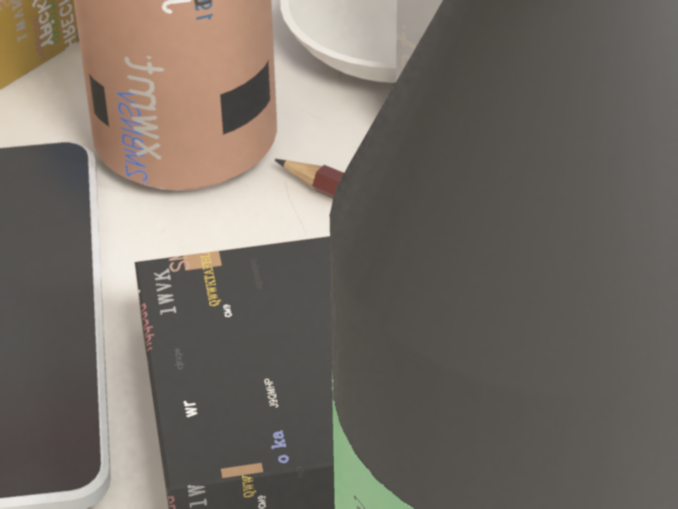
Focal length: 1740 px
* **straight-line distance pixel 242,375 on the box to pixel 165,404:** 2.3 centimetres.
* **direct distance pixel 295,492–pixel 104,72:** 16.3 centimetres.
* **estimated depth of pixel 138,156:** 56.3 centimetres.
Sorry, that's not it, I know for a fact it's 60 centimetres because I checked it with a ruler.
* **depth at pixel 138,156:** 60 centimetres.
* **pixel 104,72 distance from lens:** 58.3 centimetres.
